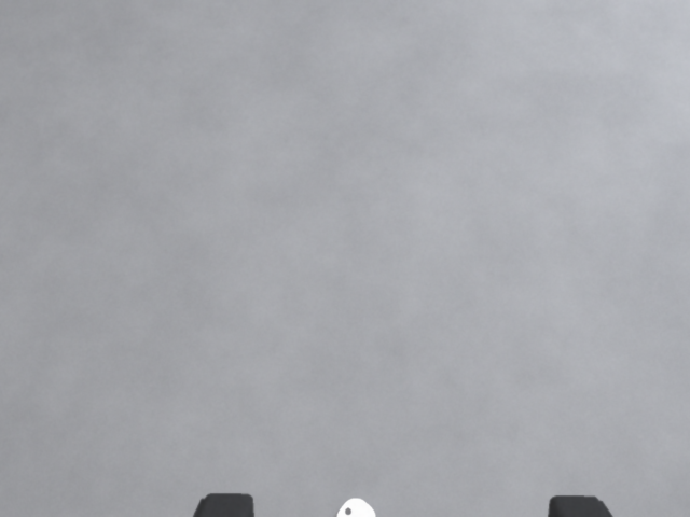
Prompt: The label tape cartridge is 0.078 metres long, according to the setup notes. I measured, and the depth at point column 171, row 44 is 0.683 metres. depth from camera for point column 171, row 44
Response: 0.683 metres

